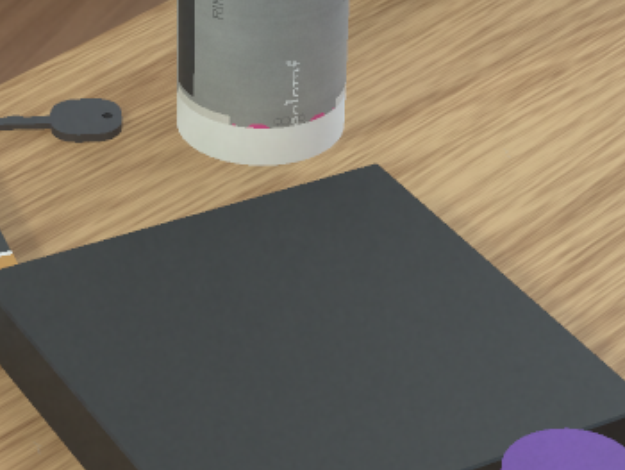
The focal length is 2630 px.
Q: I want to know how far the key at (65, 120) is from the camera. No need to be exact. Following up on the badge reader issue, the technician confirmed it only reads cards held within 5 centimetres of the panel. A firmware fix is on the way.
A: It's about 93 centimetres away.
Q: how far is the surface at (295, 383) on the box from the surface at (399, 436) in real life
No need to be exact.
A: About 4 centimetres.
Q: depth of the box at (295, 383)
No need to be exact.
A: The camera is 77 centimetres from the box at (295, 383).
